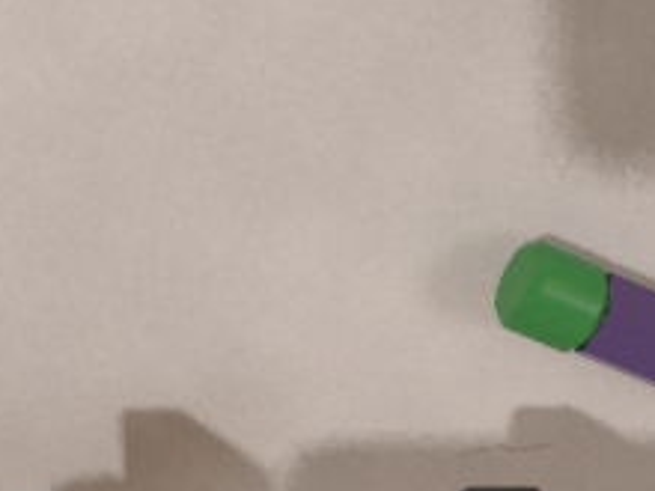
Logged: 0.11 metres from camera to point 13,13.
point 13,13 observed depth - 0.11 metres
